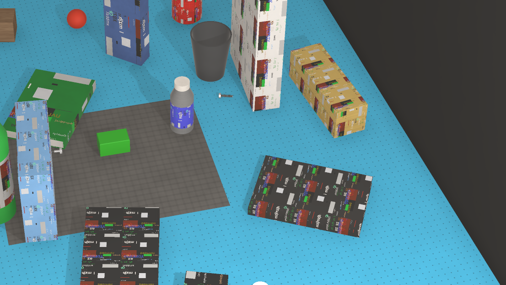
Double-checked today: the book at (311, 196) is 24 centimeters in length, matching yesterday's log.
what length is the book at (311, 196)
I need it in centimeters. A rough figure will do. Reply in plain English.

24 centimeters, as you mentioned.

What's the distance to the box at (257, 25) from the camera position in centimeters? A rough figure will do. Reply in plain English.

That's 272 centimeters.

